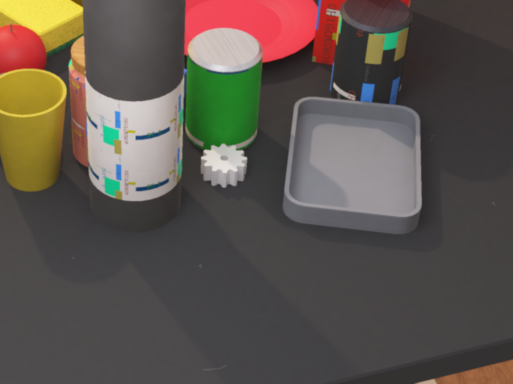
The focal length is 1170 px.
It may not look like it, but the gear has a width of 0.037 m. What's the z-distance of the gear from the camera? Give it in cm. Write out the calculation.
Actual size ~ 3.7 cm (your figure)
Opposite edges: (201, 163), (246, 167)
Size in pixels = sqrt((246 - 201)**2 + (167 - 163)**2) = 45 px
Depth = focal length * actual size / size in pixels = 1170 * 3.7 / 45 = 96.2 cm
